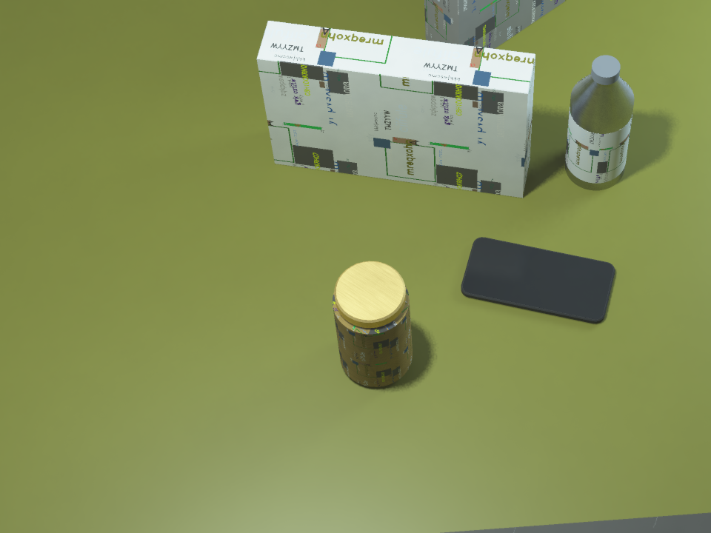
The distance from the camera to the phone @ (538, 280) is 1.84 m.
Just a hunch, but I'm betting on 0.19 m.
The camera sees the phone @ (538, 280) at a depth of 1.84 m.
